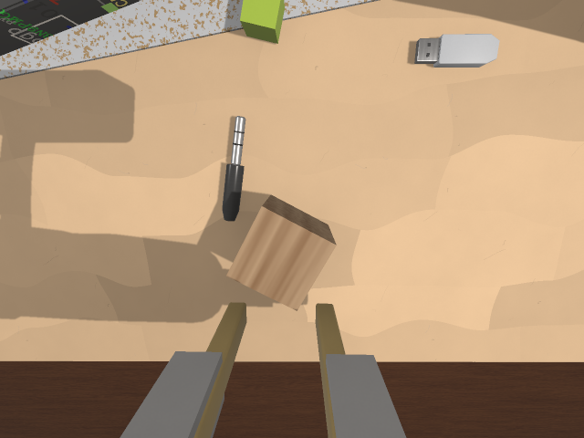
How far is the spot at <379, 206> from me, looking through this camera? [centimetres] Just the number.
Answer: 18.3
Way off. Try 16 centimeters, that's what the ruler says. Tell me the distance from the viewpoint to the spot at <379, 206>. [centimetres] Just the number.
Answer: 16
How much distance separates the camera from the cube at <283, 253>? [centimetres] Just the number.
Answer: 12.7
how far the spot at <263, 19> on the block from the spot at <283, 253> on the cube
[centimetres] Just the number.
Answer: 10.8
